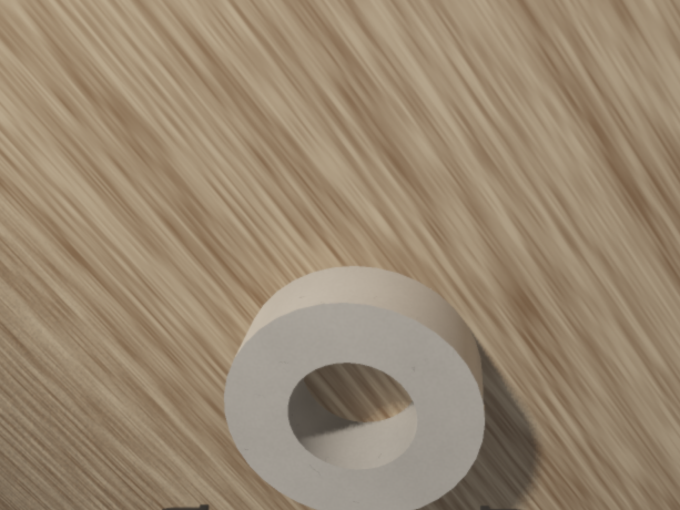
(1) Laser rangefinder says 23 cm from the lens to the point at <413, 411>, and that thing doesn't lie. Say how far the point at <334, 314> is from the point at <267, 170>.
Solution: Around 4.6 cm
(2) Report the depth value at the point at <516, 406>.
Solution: Around 23.2 cm
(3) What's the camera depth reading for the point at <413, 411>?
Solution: 23 cm
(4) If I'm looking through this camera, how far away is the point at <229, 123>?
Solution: Around 20.6 cm
